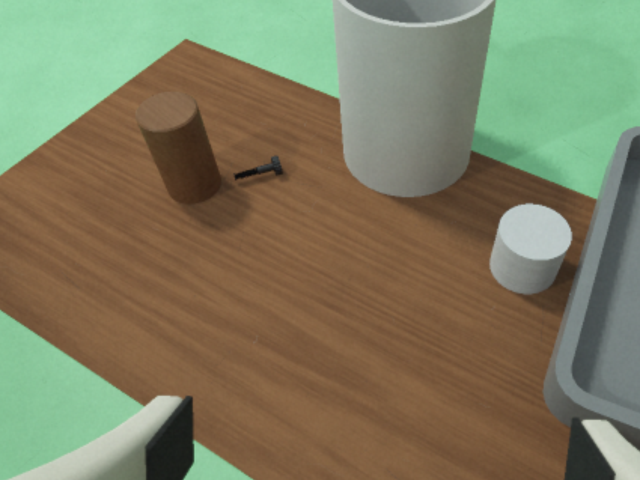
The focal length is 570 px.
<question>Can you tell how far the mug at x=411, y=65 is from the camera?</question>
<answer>27.5 cm</answer>
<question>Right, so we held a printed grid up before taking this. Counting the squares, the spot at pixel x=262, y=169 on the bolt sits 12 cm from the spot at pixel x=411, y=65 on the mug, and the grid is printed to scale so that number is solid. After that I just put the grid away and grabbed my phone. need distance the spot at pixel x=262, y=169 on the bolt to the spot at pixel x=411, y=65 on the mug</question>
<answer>12 cm</answer>
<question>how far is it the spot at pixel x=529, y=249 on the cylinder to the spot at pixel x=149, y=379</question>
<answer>19.3 cm</answer>
